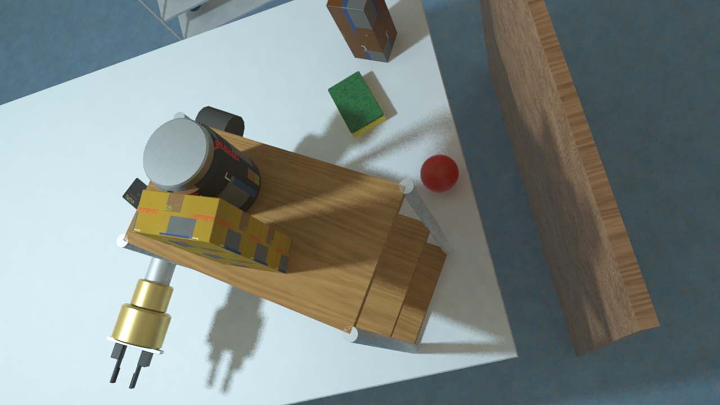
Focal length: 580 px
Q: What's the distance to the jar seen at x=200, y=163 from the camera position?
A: Its depth is about 0.623m.
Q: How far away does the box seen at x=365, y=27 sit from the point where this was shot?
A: Looks like 1.08m.
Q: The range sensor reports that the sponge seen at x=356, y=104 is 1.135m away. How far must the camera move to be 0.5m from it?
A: Going by the figure you gave, it's 0.635m.
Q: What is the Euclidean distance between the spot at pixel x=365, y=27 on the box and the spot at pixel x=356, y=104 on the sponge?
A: I get 0.148m.
